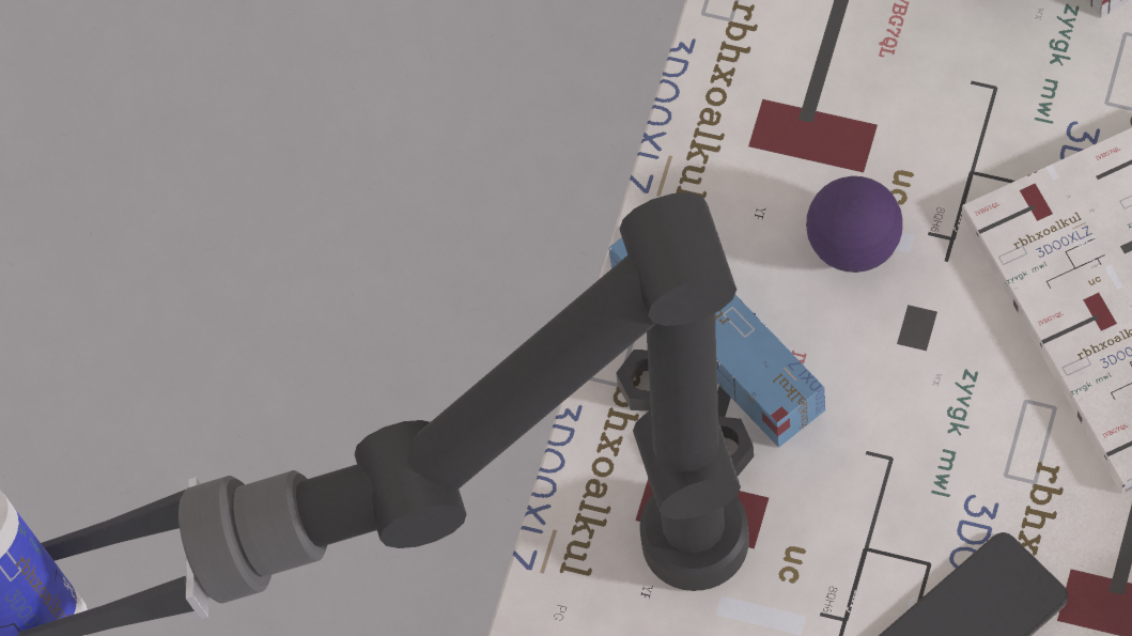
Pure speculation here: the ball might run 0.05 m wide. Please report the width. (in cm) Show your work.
Depth ≈ 358.5 cm
Opposite edges: (806, 224), (902, 224)
Span in the image = 902 − 806 = 96 px
Focal length ≈ 5060 px
Physical span = depth × span in the image ÷ focal length = 358.5 × 96 ÷ 5060 = 6.8 cm
